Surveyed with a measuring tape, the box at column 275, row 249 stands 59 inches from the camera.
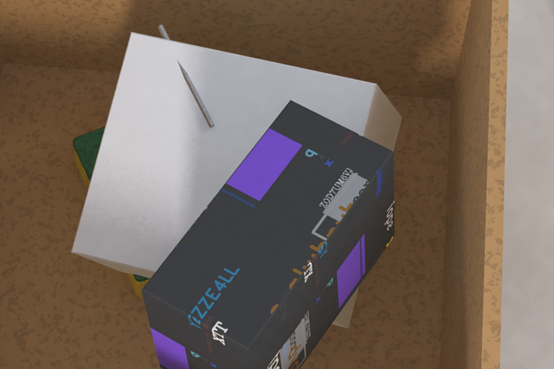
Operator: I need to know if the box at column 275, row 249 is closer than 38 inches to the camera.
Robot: No.
